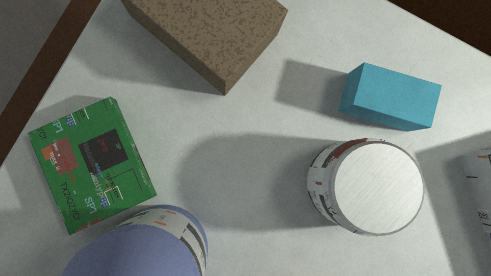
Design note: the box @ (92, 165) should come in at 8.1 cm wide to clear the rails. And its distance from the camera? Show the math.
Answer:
Physical span ≈ 7.7 cm
Edges: (48, 183), (135, 146)
Span in pixels = √((135 - 48)² + (183 - 146)²) = 95 px
Focal length ≈ 550 px
Distance = focal length × physical span / span in pixels = 550 × 7.7 / 95 = 44.6 cm
